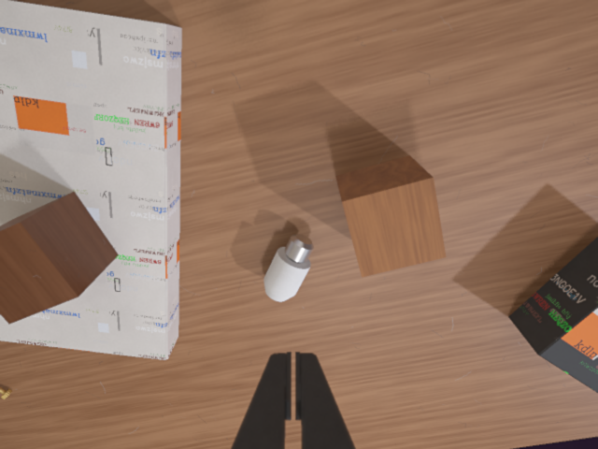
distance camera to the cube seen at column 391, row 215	0.184 m
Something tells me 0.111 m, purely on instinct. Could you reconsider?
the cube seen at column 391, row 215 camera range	0.184 m
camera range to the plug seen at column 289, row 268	0.222 m
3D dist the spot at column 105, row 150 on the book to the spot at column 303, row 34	0.117 m
